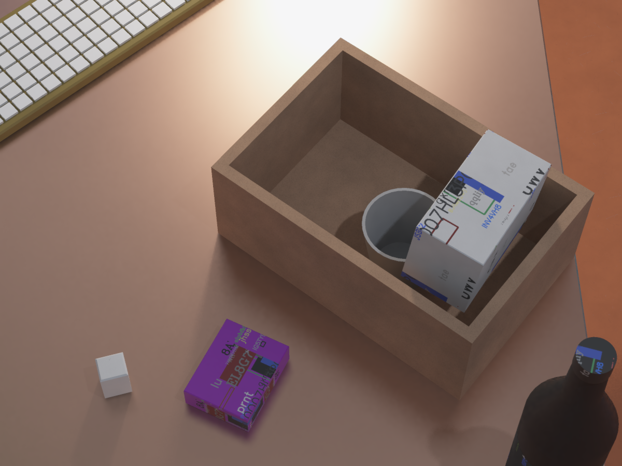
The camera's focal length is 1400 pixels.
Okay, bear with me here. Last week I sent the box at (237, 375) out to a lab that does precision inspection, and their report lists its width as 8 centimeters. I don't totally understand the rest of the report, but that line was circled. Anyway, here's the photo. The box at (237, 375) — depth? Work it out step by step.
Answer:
Real size = 8.0 cm (from the question)
Endpoints: (204, 356), (269, 392)
Apparent size = sqrt((269 - 204)^2 + (392 - 356)^2) = 74 px
Distance = focal length * real size / apparent size = 1400 * 8.0 / 74 = 151.4 cm
